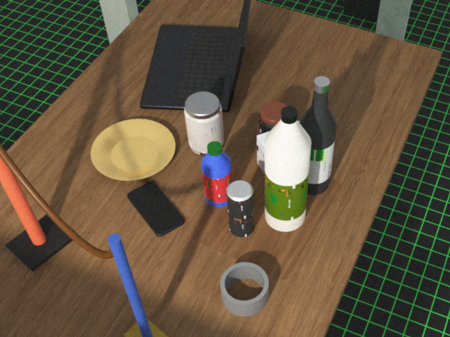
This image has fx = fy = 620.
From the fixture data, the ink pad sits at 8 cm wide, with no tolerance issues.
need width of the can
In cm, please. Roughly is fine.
5 cm
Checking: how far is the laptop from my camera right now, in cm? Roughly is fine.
163 cm
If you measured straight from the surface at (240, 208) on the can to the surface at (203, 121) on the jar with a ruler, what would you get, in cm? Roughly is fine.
25 cm
